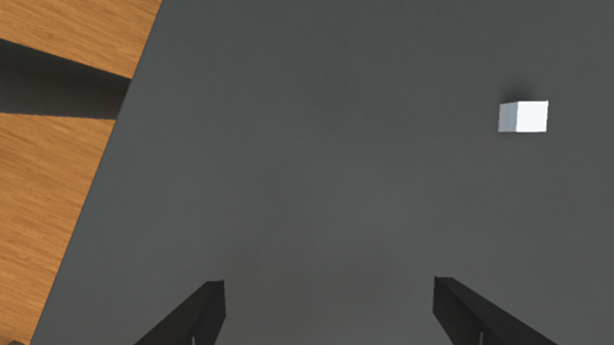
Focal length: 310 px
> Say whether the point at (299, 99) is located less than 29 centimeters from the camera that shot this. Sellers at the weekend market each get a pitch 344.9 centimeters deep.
yes
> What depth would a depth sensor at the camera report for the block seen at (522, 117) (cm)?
23.2
